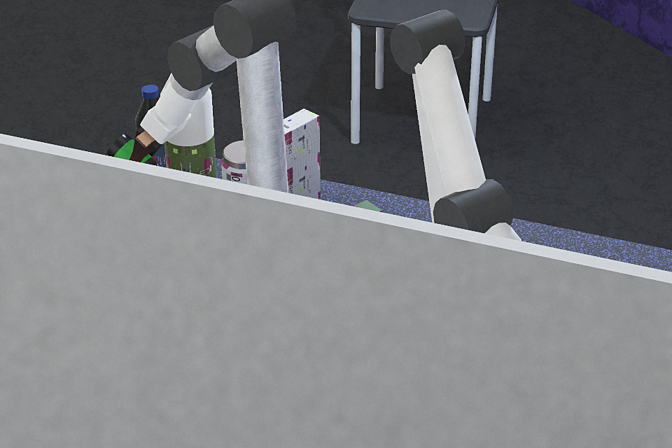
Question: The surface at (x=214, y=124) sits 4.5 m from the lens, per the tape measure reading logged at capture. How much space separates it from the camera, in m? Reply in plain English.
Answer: The answer is 4.5 m.

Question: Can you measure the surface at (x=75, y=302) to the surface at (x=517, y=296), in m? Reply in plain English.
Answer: It comes to 0.6 m.

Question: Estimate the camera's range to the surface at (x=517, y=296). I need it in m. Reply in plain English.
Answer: The camera is 1.49 m from the surface at (x=517, y=296).

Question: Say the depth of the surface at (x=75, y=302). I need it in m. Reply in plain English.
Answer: That's 1.75 m.

